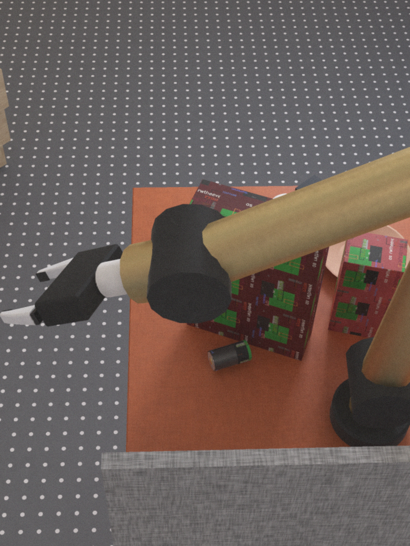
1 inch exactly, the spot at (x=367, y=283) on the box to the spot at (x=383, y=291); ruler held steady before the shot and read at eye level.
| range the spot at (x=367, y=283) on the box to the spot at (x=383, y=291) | 1 inch. |
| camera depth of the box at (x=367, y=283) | 44 inches. |
